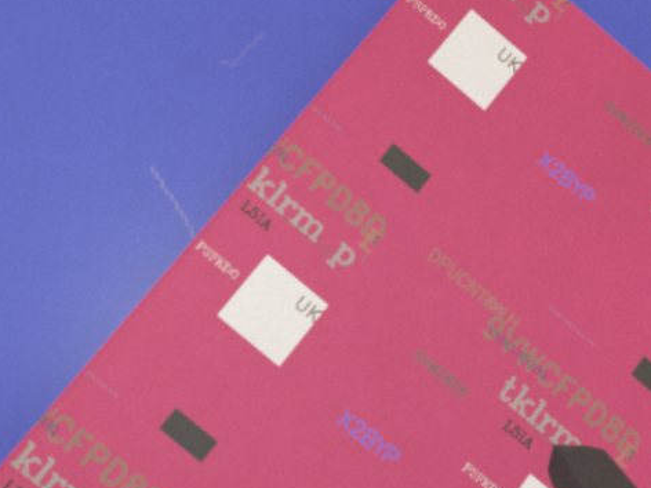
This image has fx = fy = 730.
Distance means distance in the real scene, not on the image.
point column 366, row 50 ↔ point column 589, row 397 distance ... 83 millimetres
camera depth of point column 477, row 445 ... 143 millimetres
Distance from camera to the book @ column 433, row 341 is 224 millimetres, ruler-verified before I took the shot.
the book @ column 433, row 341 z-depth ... 224 millimetres
